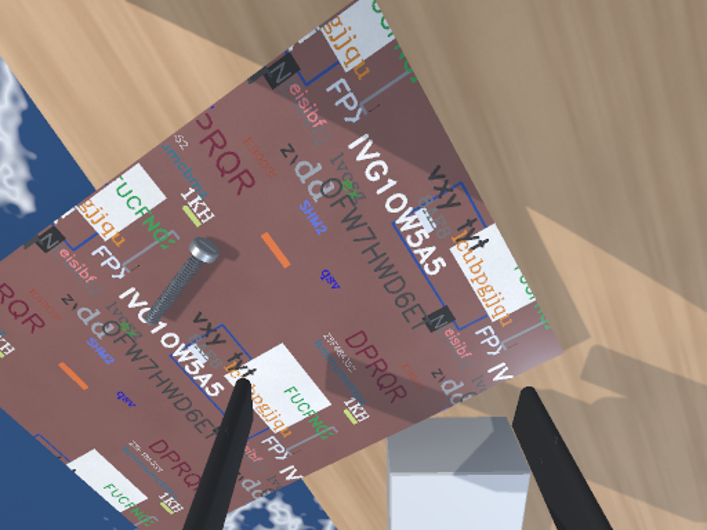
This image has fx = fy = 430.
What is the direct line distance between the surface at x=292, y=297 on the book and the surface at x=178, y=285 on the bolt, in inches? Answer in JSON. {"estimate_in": 1.5}
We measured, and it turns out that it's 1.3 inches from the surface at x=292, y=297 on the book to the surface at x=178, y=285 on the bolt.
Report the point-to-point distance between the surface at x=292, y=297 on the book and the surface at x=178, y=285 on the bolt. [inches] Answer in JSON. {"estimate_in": 1.3}
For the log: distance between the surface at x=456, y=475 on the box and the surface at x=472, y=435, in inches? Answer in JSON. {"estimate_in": 0.8}
